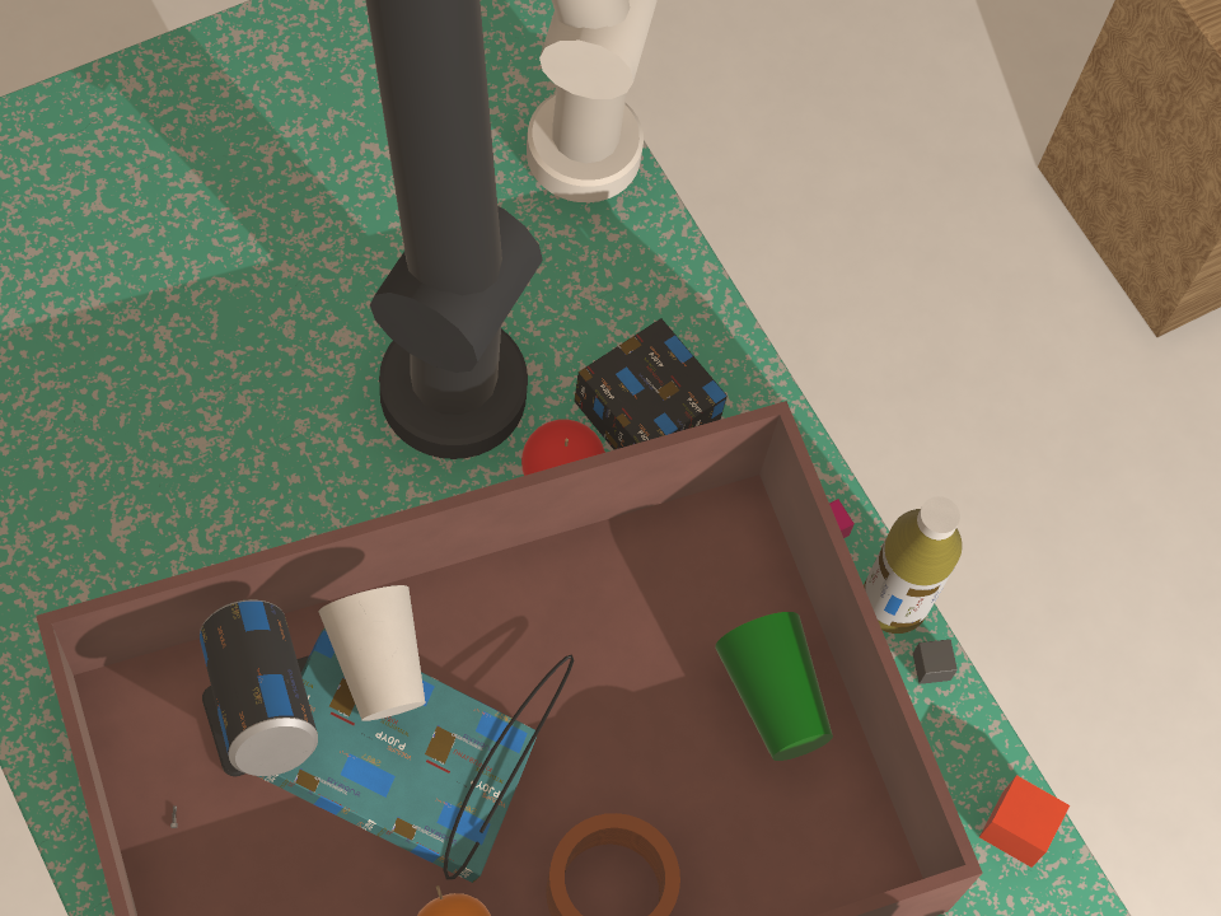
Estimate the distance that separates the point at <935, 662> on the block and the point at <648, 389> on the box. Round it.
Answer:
About 0.3m apart.
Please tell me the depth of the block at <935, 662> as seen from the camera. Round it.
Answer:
I'd estimate 1.8m.
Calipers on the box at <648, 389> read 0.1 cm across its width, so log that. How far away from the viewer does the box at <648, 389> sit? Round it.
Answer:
The camera is 1.9m from the box at <648, 389>.
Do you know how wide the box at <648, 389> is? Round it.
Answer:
That 0.1 cm doesn't fit this picture. I'd estimate 0.1m.
